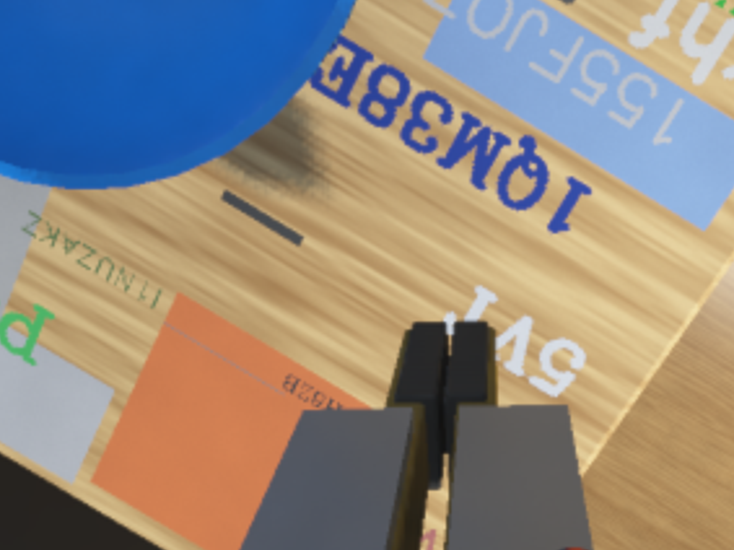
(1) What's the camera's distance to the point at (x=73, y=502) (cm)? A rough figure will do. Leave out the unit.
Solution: 60
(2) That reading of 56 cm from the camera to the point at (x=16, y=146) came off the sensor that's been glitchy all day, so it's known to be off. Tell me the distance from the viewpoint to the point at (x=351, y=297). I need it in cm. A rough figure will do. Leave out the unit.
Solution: 20
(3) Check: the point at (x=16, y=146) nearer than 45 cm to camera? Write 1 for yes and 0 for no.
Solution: 1
